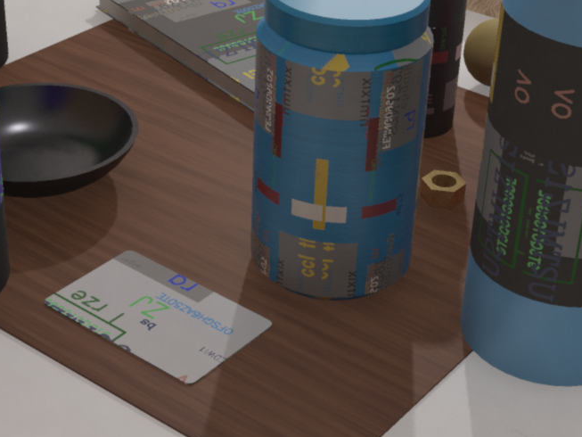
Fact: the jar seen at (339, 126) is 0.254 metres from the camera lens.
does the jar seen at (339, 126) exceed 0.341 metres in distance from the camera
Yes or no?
No
